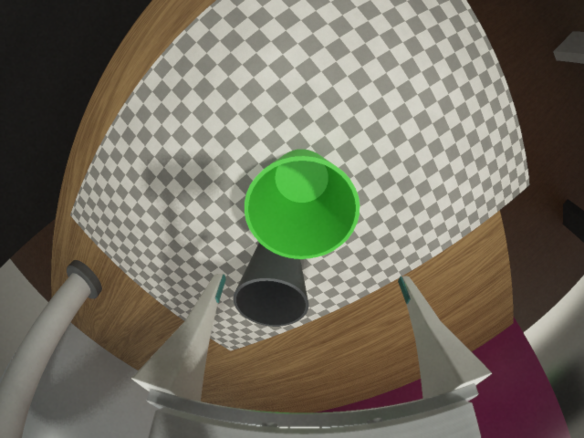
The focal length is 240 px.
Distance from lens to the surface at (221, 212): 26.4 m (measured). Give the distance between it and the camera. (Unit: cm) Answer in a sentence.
That 26.4 m doesn't fit this picture. I'd estimate 26.4 cm.
